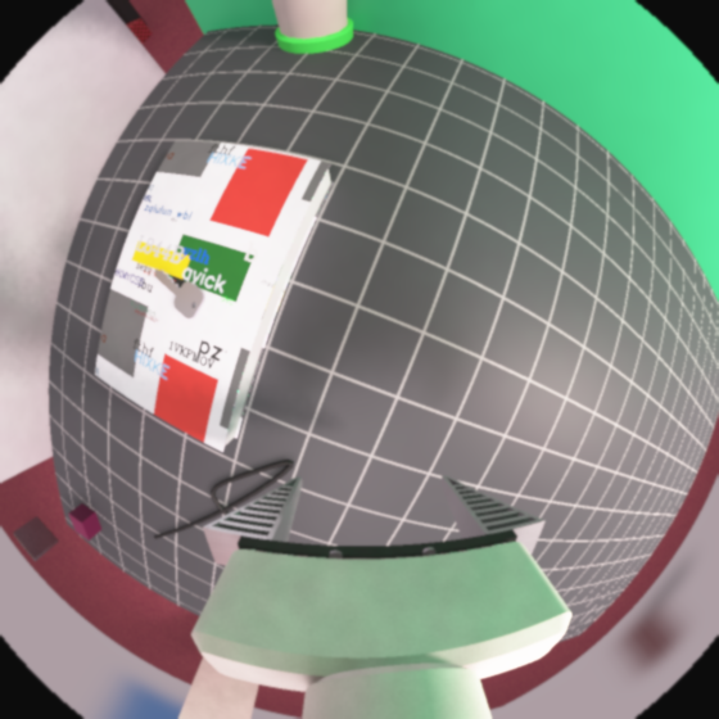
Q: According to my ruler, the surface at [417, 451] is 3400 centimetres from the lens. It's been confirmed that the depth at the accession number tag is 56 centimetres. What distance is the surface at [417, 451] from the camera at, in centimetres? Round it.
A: 3400 centimetres can't be right. It looks like about 22 centimetres.
